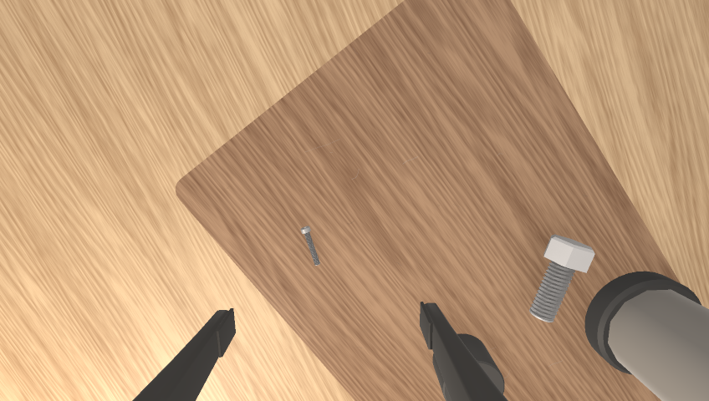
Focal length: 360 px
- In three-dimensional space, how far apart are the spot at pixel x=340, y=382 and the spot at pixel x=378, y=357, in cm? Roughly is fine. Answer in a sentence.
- The direct distance between the spot at pixel x=340, y=382 and the spot at pixel x=378, y=357 works out to 4 cm.
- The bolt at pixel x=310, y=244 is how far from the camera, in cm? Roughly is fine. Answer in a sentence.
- The camera is separated from the bolt at pixel x=310, y=244 by 30 cm.
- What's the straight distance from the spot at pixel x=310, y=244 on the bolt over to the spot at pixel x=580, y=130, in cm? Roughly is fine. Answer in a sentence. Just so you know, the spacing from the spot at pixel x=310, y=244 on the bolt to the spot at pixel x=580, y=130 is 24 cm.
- From the spot at pixel x=310, y=244 on the bolt to the spot at pixel x=580, y=130 it is 24 cm.
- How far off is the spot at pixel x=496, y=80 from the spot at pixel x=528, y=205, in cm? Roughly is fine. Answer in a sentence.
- The direct distance between the spot at pixel x=528, y=205 and the spot at pixel x=496, y=80 works out to 11 cm.
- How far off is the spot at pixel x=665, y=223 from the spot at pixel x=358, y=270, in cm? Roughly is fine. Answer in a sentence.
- Measured in 3D, the distance from the spot at pixel x=358, y=270 to the spot at pixel x=665, y=223 is 27 cm.
